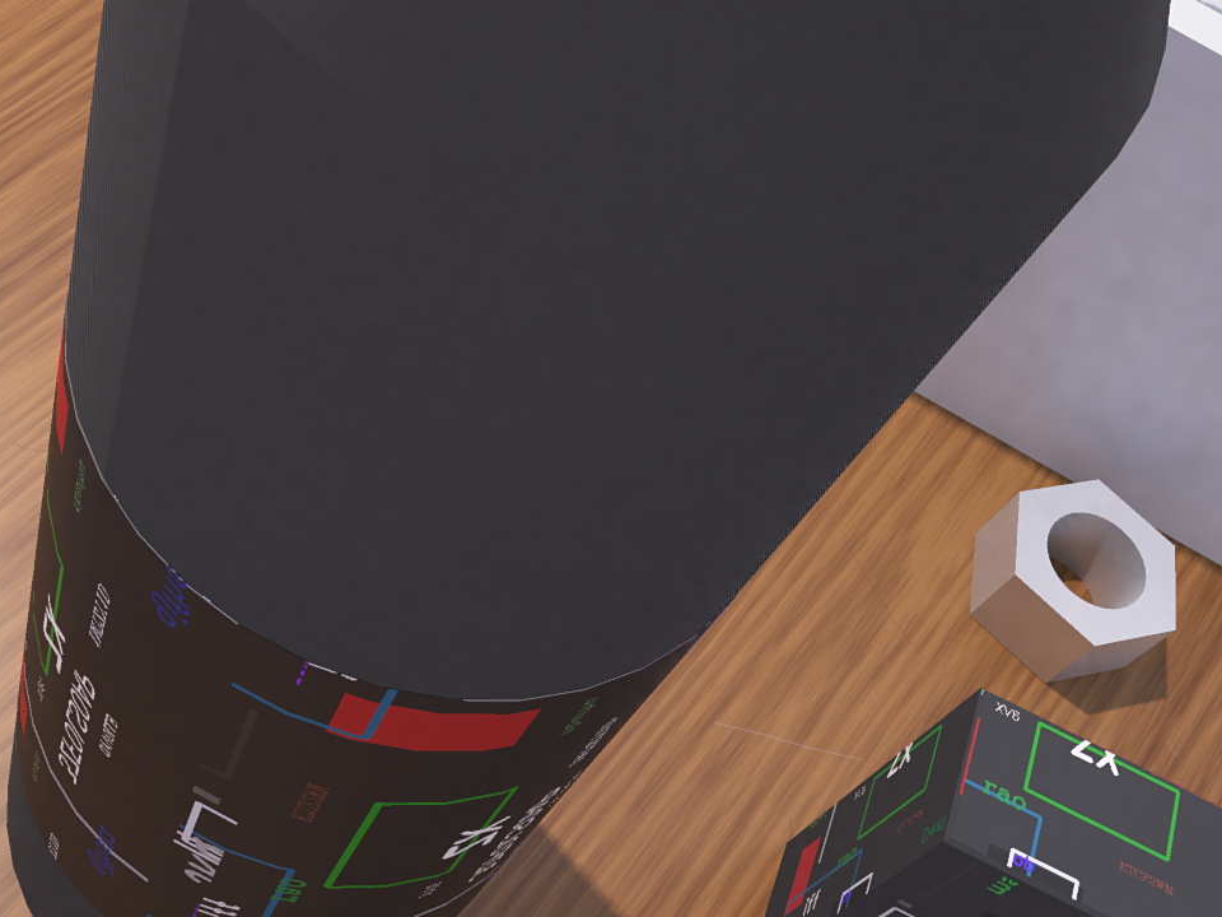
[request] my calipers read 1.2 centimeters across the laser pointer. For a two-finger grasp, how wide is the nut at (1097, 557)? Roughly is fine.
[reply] 4 centimeters
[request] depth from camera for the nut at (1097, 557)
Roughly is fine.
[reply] 41 centimeters
